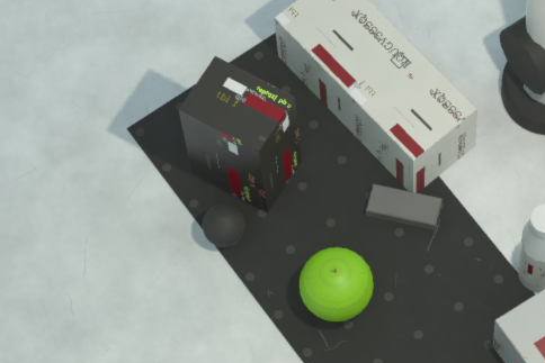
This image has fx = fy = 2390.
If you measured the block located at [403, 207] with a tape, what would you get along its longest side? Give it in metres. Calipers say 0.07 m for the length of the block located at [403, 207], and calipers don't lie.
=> Using the given value, 0.07 m.
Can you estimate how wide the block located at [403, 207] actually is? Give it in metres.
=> 0.03 m
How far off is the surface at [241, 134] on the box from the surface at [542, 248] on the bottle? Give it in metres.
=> It comes to 0.3 m.
